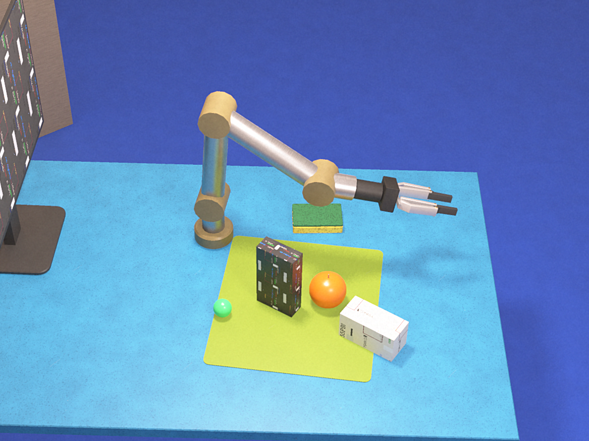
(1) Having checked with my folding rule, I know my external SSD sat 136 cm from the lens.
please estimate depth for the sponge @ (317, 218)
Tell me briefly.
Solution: Roughly 250 cm.
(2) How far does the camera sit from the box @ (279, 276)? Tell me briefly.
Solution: The camera is 225 cm from the box @ (279, 276).
